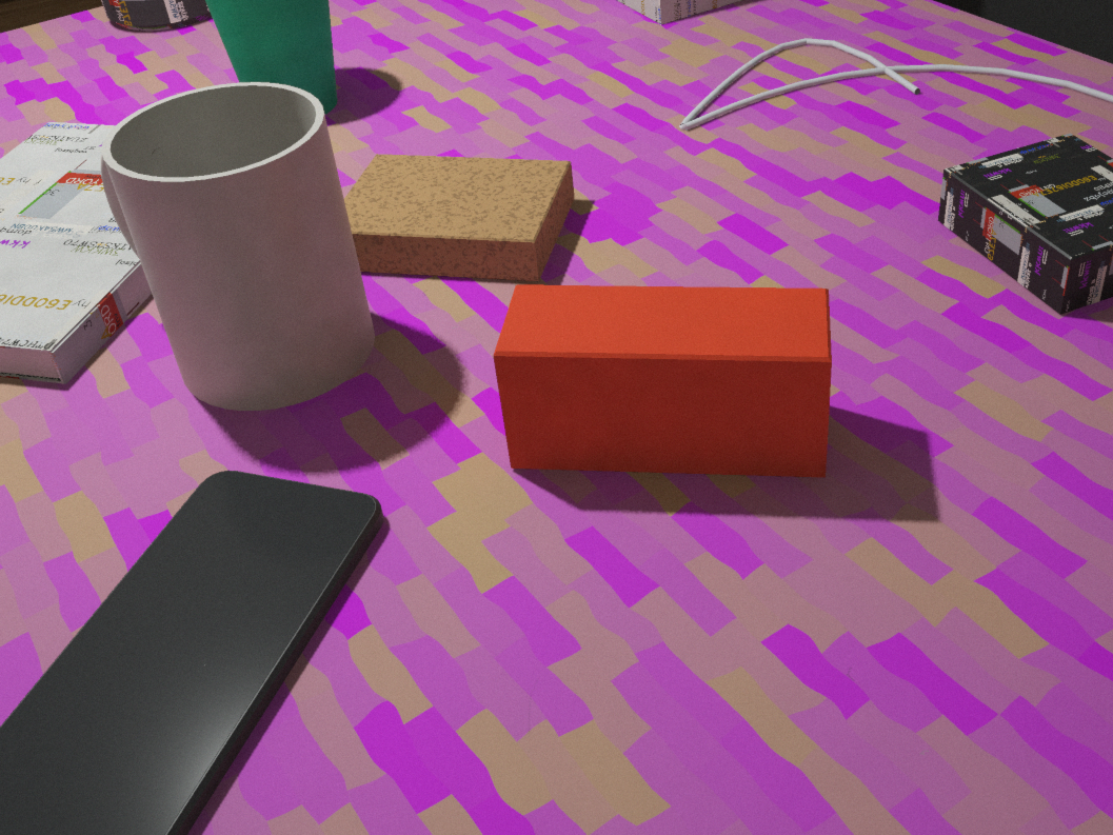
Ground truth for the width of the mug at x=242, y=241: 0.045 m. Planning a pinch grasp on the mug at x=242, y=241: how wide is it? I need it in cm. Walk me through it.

True size ≈ 4.5 cm (given)
No estimate is needed, so the answer is 4.5 cm.
